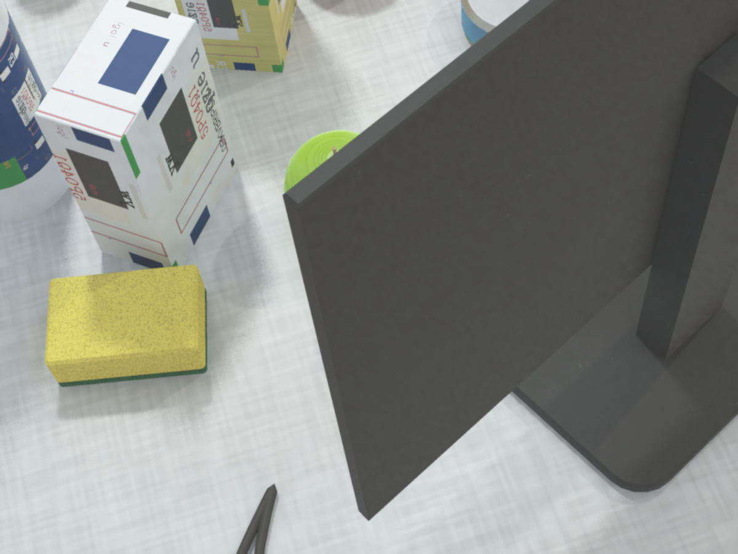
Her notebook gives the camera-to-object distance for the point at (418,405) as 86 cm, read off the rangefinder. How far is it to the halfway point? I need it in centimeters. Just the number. 43
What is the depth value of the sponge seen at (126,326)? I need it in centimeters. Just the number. 113.6
